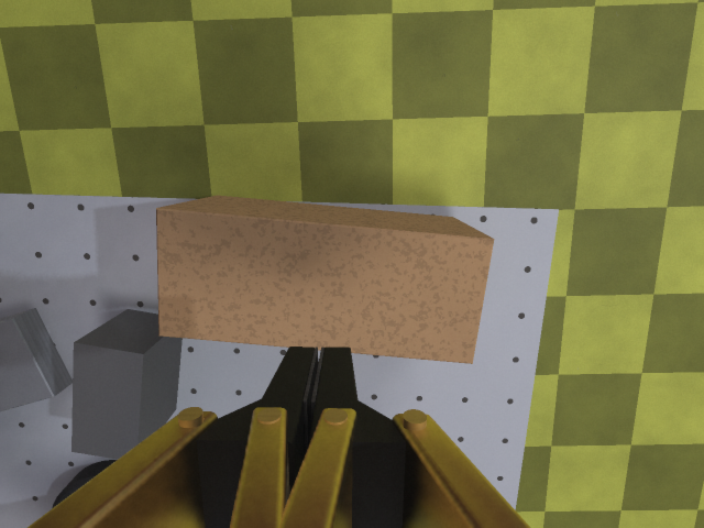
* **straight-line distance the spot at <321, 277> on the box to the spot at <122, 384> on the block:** 0.142 metres
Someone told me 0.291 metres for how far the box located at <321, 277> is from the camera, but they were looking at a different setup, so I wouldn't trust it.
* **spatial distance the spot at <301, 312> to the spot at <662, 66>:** 0.258 metres
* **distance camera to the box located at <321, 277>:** 0.19 metres
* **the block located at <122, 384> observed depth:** 0.236 metres
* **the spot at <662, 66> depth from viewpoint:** 0.245 metres
